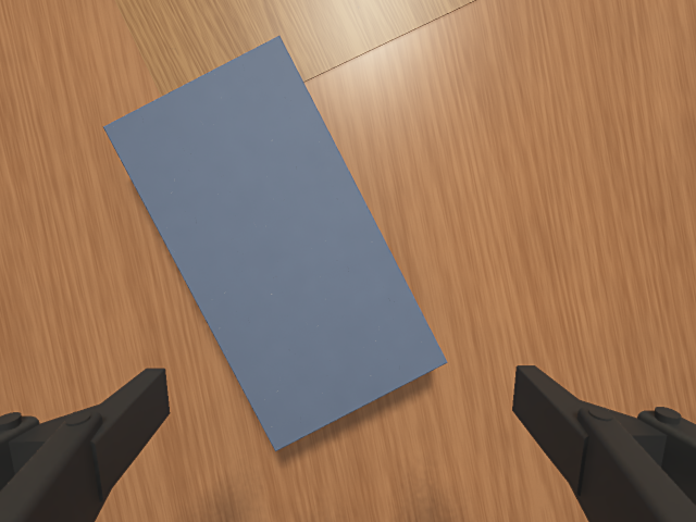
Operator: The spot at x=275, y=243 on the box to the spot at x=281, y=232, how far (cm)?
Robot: It comes to 0.7 centimetres.
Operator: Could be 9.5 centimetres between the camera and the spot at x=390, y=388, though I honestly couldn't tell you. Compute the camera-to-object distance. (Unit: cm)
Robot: 21.6 centimetres, roughly.
